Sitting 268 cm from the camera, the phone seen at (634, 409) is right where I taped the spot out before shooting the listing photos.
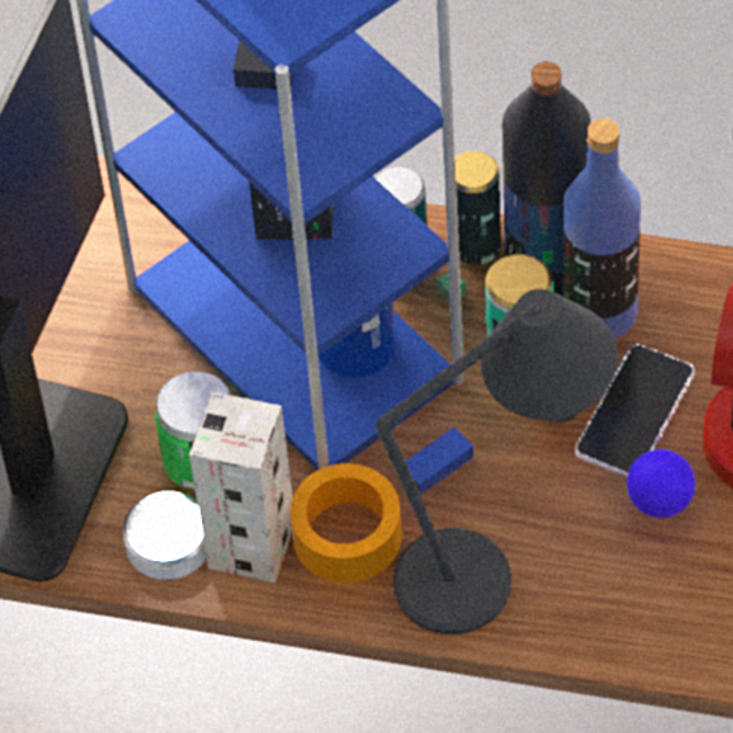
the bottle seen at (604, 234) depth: 260 cm
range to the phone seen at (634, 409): 268 cm
